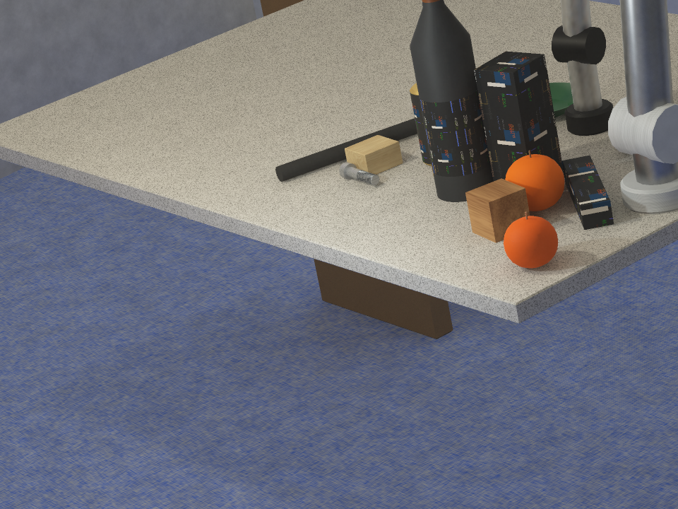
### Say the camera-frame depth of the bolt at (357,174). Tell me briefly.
Estimated at 3.61 metres.

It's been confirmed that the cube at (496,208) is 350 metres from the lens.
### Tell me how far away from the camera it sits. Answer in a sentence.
About 3.29 metres, going by the photo. Is 350 metres a typo?

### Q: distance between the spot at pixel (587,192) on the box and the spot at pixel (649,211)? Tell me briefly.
Looks like 0.09 metres.

